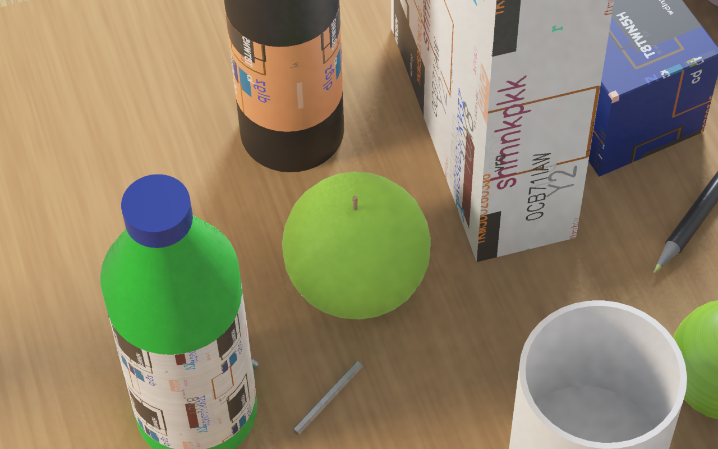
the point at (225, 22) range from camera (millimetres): 1098
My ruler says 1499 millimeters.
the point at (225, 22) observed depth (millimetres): 1499
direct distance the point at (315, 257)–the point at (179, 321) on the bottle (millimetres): 177
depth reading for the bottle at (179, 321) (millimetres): 1127
